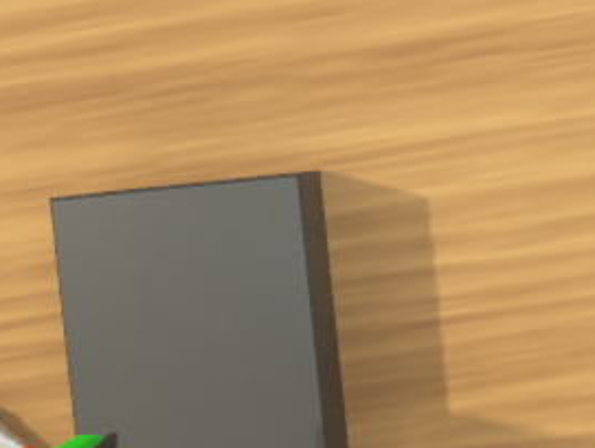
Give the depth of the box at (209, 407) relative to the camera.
The camera sees the box at (209, 407) at a depth of 21.2 centimetres.
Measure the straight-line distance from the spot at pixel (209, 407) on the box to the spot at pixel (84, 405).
Measured in 3D, the distance from the spot at pixel (209, 407) on the box to the spot at pixel (84, 405) is 2.9 centimetres.
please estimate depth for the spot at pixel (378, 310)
The spot at pixel (378, 310) sits 24.1 centimetres from the camera.
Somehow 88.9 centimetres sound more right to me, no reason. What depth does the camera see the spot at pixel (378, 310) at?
The camera sees the spot at pixel (378, 310) at a depth of 24.1 centimetres.
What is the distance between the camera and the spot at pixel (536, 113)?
The camera sees the spot at pixel (536, 113) at a depth of 23 centimetres.
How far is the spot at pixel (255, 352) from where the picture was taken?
Seen from the camera, the spot at pixel (255, 352) lies at a depth of 21 centimetres.
